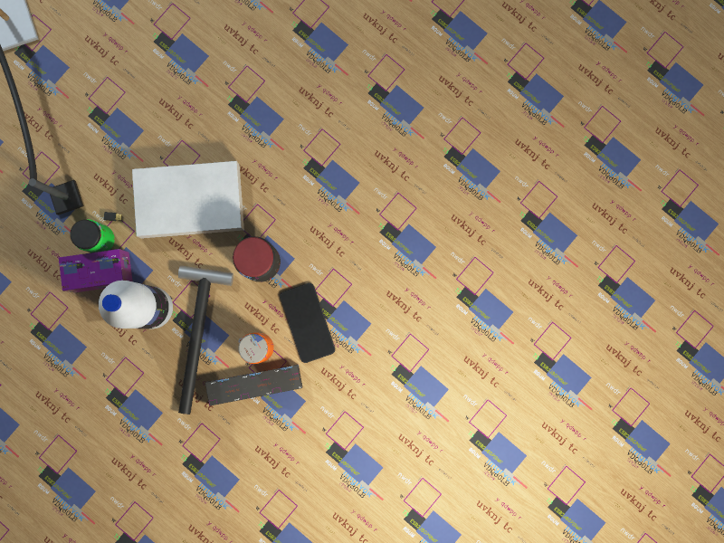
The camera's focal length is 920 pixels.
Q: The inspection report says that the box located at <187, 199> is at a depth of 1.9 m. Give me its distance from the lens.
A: 1.9 m
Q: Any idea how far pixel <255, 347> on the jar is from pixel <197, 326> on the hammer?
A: ~0.16 m
